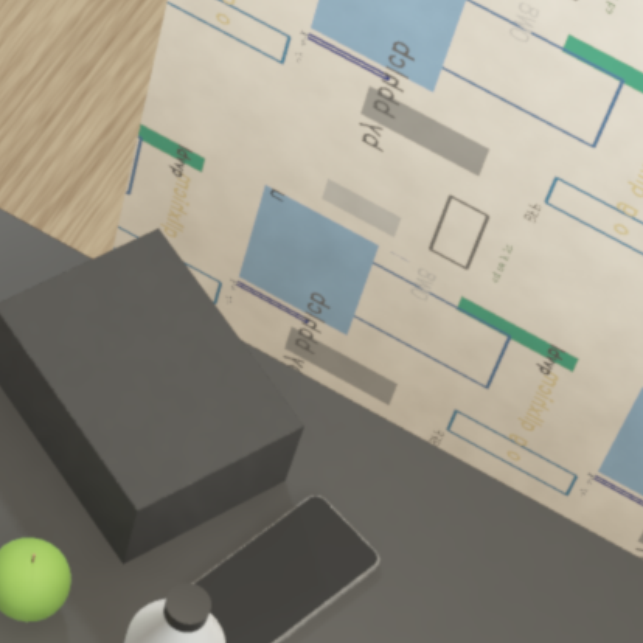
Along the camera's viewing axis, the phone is 2.19 meters out.
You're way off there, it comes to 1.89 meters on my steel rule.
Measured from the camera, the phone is 1.89 meters away.
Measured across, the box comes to 0.14 meters.
